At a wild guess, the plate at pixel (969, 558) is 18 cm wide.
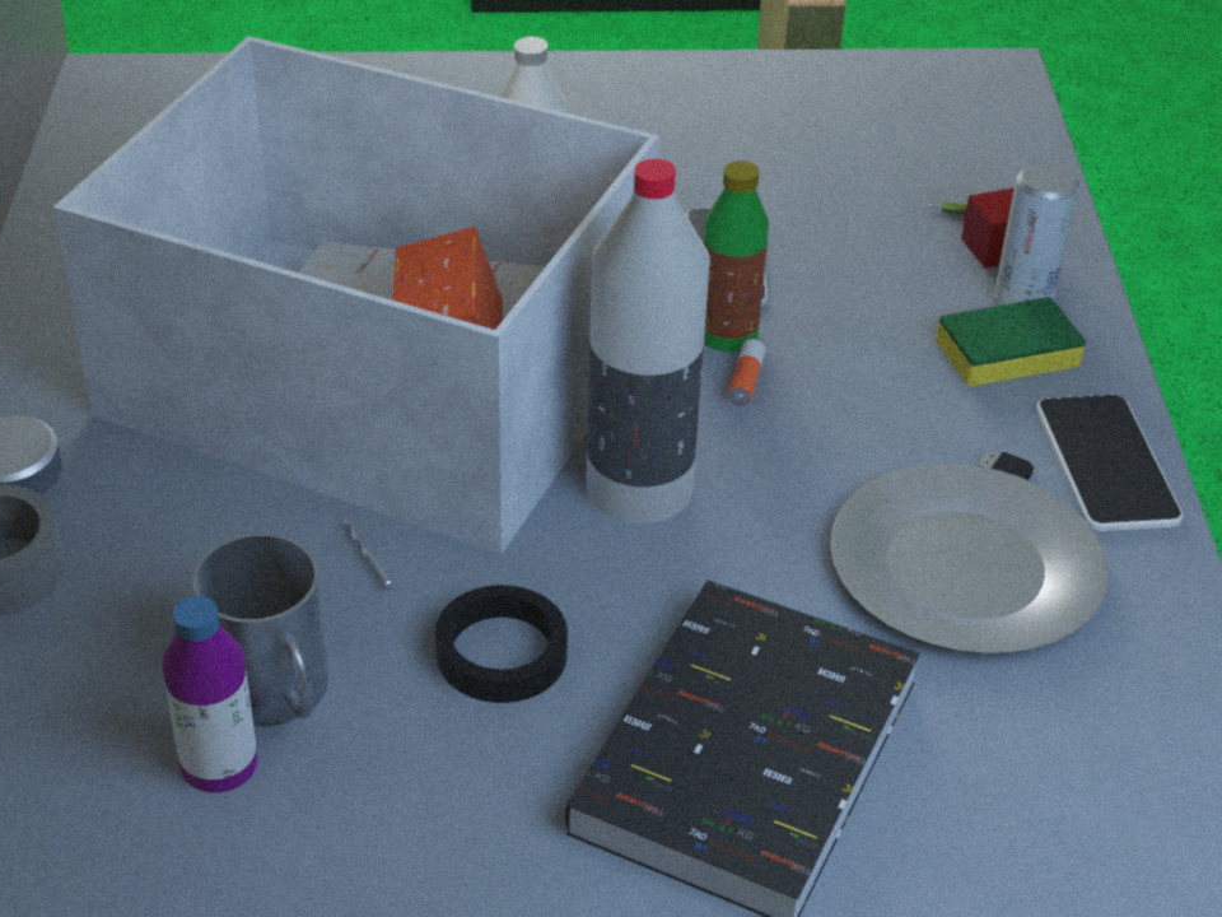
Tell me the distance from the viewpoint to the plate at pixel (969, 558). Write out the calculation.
Physical size ≈ 21.0 cm
Opposite edges: (831, 530), (1106, 585)
Size in pixels = sqrt((1106 - 831)^2 + (585 - 530)^2) = 280 px
Focal length ≈ 1990 px
Depth = focal length * physical size / size in pixels = 1990 * 21.0 / 280 = 149.2 cm
